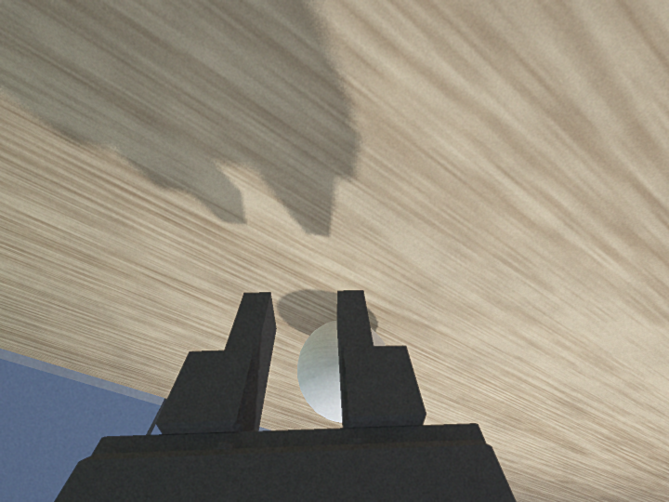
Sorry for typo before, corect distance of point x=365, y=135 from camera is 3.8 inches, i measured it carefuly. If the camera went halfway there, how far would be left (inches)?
1.9

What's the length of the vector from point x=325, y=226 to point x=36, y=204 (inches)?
5.8

